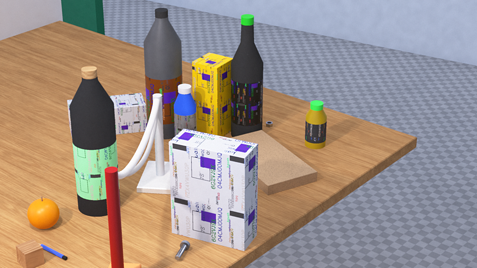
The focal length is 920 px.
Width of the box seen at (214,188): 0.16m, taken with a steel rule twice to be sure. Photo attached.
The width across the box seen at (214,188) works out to 0.16m.
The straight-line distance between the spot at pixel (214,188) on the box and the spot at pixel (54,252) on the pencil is 0.31m.
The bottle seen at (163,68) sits 2m from the camera.
